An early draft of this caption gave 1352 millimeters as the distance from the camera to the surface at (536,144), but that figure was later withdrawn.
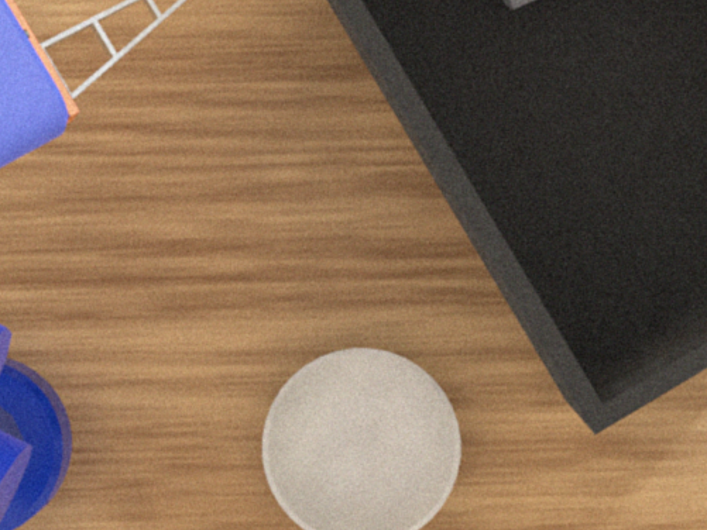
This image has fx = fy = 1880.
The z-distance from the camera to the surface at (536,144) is 1046 millimeters.
